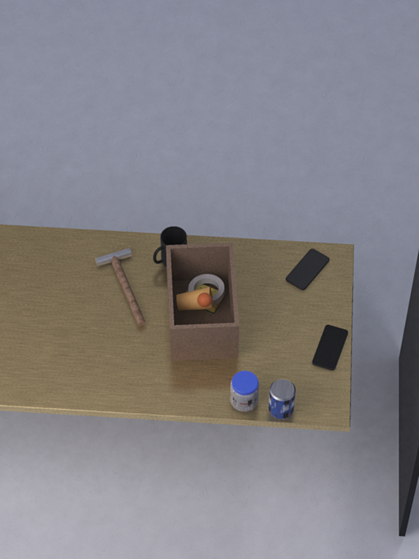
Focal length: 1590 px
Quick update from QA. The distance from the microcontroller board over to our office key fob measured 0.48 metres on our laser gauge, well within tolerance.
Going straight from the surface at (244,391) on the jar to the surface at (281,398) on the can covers 0.11 metres.
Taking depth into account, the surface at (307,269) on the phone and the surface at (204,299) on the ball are 0.41 metres apart.
